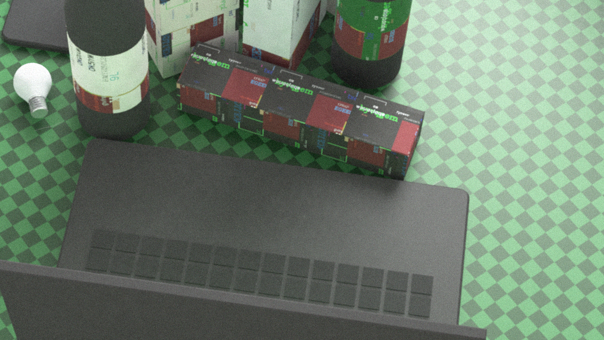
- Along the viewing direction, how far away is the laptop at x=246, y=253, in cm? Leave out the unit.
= 119.1
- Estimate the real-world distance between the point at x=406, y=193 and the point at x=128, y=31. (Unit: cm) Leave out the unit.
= 25.7
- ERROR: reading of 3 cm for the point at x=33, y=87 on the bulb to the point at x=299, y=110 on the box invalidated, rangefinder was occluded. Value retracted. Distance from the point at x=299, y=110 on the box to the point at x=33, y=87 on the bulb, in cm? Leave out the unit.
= 21.6
